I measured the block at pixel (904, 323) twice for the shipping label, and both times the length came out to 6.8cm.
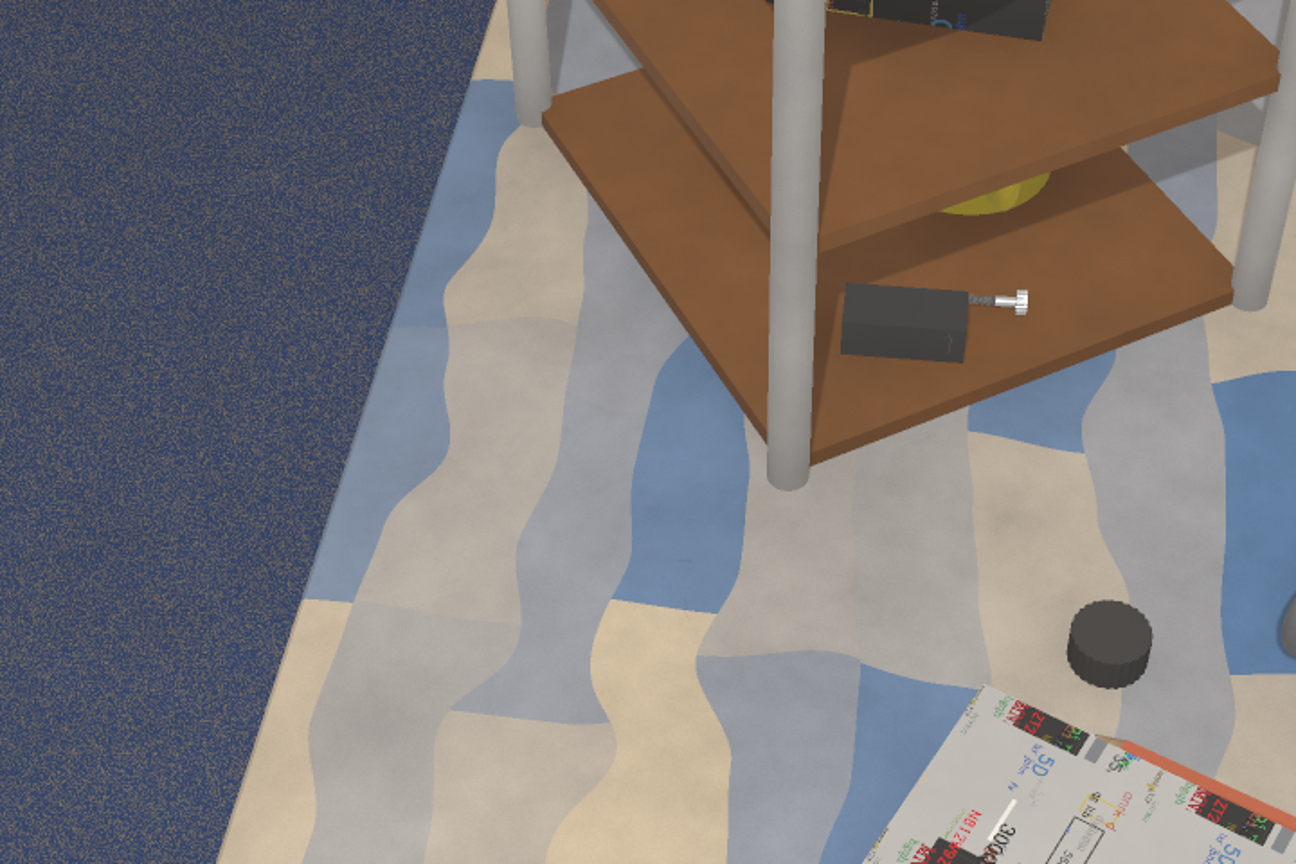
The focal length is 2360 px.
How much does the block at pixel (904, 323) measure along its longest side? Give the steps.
Actual size = 6.8 cm (from the question)
No estimate is needed, so the answer is 6.8 cm.
